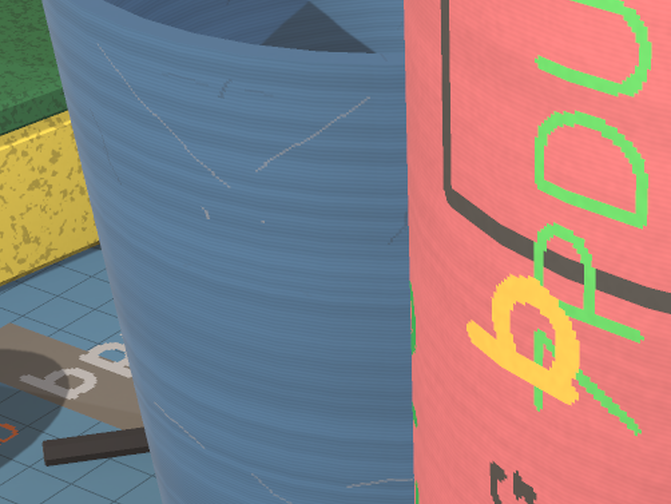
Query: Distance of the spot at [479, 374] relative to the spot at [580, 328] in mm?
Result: 14mm.
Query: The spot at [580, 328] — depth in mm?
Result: 168mm.
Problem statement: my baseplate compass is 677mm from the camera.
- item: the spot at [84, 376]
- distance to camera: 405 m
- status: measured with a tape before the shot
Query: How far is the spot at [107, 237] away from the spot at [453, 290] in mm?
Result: 126mm.
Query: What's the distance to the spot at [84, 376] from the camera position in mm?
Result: Roughly 405mm. The 405 m figure must have the wrong number or unit.
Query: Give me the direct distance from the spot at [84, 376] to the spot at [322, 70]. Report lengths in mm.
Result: 153mm.
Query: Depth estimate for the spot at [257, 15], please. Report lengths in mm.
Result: 342mm.
